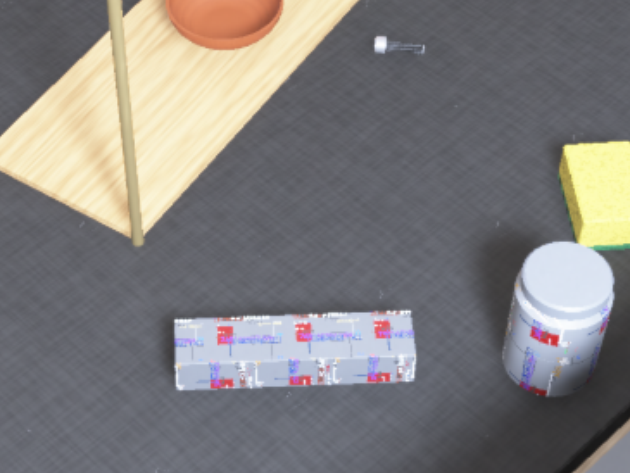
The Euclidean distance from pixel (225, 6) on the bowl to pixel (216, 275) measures 0.32 metres.
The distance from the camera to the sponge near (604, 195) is 1.35 metres.
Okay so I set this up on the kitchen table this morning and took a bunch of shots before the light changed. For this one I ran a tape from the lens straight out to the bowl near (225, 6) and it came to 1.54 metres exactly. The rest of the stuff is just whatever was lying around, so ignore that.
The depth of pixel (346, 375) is 1.26 metres.
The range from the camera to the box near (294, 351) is 1.25 metres.
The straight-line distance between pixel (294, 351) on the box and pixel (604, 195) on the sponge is 0.3 metres.
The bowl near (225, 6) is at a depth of 1.54 metres.
